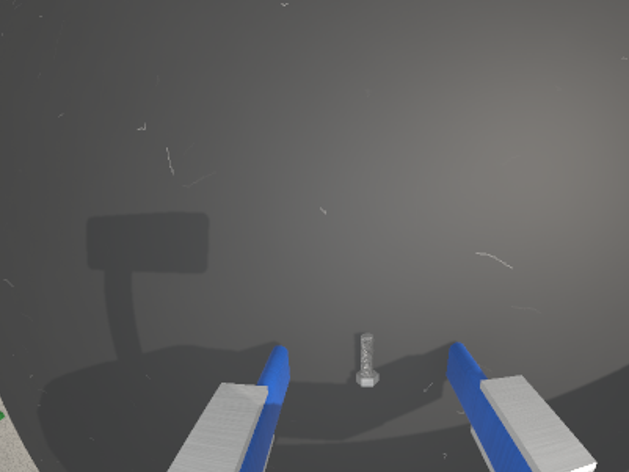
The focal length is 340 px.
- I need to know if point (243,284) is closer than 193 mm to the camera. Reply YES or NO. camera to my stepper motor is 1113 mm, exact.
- YES
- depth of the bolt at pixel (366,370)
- The bolt at pixel (366,370) sits about 144 mm away.
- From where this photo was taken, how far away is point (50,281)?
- The camera is 179 mm from point (50,281).
